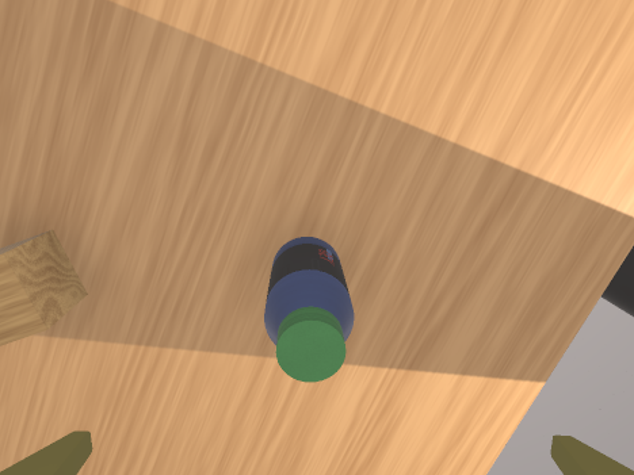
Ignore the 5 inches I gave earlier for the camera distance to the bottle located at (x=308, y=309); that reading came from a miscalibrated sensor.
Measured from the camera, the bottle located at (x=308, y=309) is 7 inches away.
